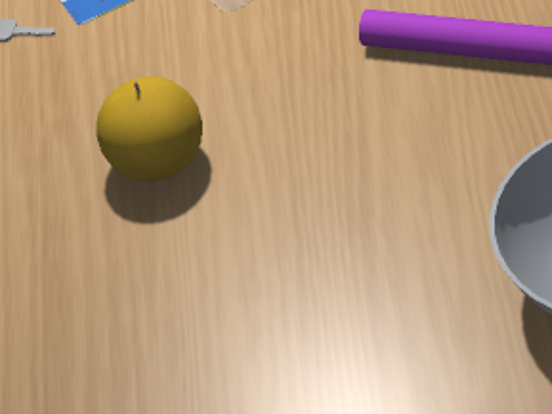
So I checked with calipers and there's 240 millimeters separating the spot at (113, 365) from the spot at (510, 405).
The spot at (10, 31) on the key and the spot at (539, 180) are 430 millimeters apart.
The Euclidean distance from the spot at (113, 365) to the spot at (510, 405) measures 240 millimeters.
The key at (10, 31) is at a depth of 1460 millimeters.
